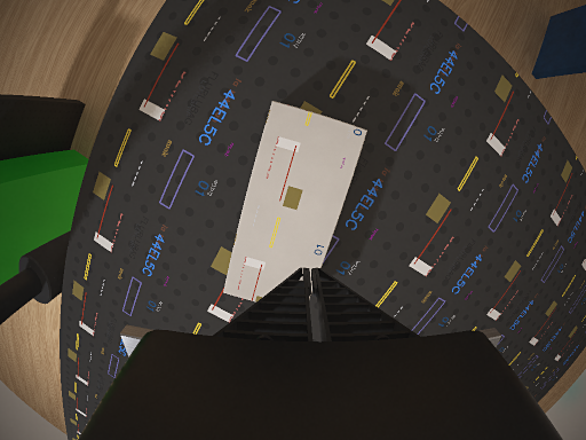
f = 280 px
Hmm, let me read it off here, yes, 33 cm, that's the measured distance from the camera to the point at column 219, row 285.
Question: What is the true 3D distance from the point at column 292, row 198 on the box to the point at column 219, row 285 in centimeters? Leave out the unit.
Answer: 15.3

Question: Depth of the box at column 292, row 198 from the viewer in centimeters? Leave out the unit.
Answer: 25.7

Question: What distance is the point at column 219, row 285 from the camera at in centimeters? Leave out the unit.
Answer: 33

